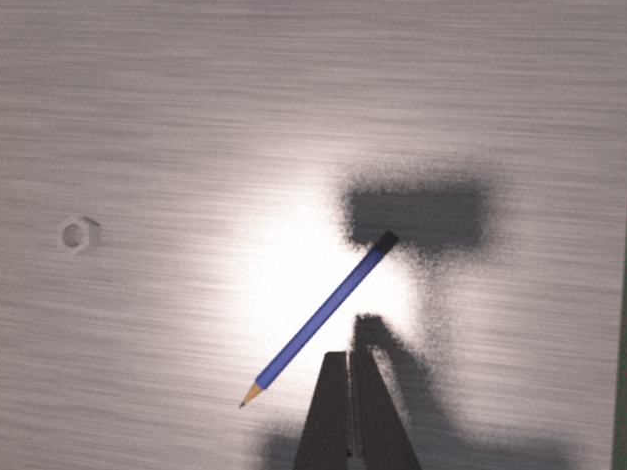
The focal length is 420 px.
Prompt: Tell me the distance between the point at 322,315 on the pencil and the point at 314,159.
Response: Around 0.084 metres.

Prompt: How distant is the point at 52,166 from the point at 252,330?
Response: Around 0.153 metres.

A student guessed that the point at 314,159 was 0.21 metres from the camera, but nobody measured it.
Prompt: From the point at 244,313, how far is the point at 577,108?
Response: Around 0.203 metres.

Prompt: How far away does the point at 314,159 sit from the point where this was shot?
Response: Around 0.228 metres.

